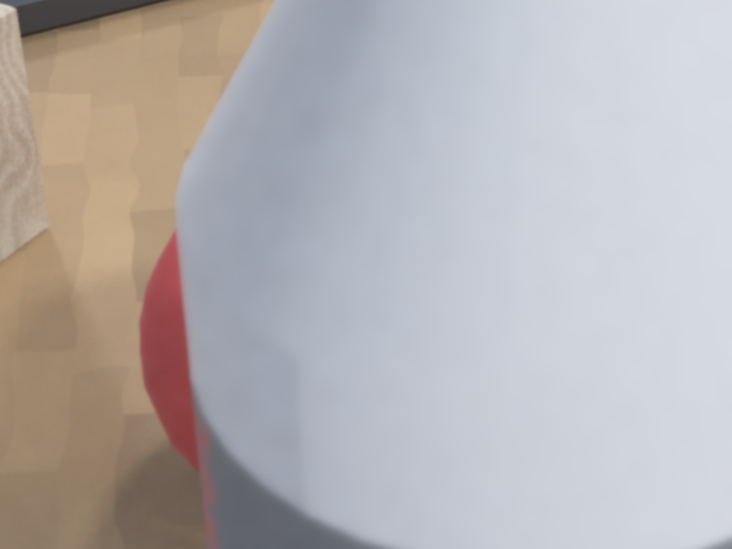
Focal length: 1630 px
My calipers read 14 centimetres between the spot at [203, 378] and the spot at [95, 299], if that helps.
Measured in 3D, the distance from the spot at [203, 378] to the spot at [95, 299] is 14 centimetres.
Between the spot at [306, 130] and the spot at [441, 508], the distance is 2.2 centimetres.
